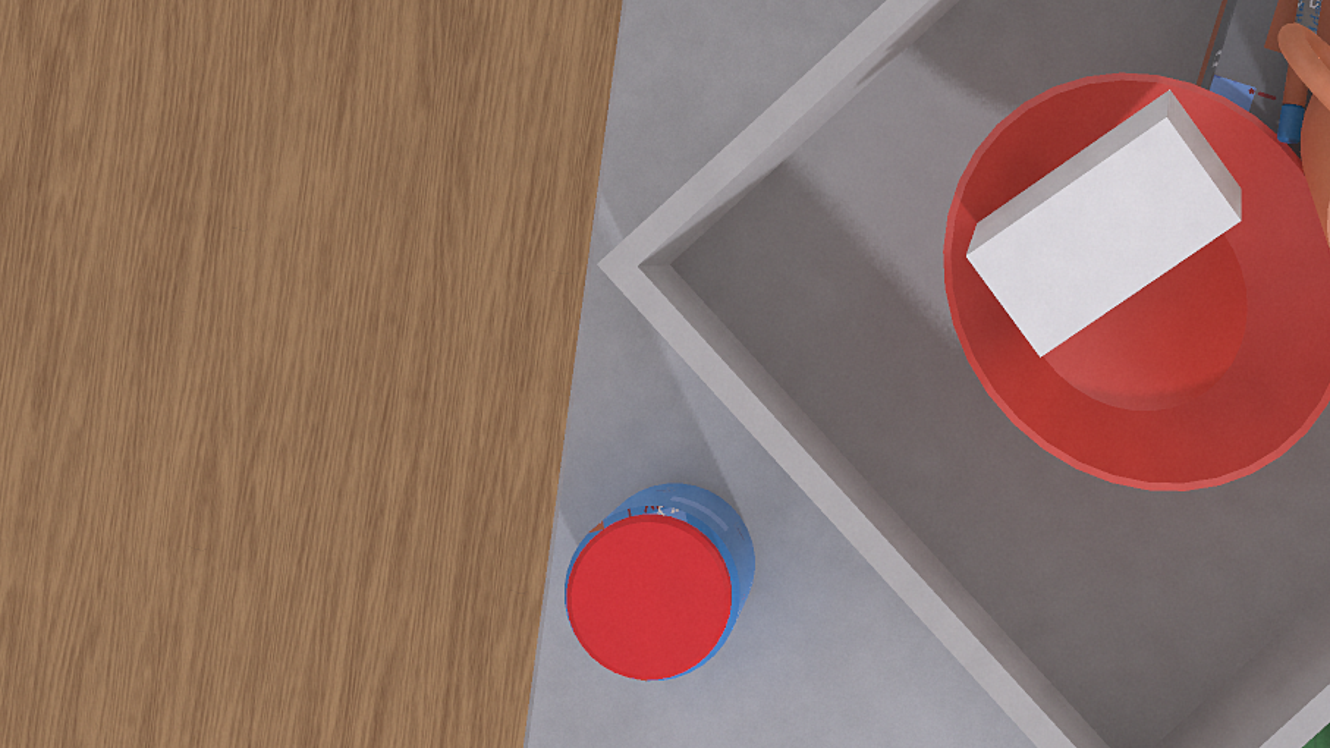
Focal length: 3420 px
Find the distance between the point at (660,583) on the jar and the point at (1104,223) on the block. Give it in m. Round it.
roughly 0.2 meters
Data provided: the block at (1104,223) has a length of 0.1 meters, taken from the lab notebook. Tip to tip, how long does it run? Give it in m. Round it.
0.1 meters
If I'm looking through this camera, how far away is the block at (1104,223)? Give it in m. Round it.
roughly 1.3 meters
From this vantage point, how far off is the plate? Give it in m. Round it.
roughly 1.4 meters
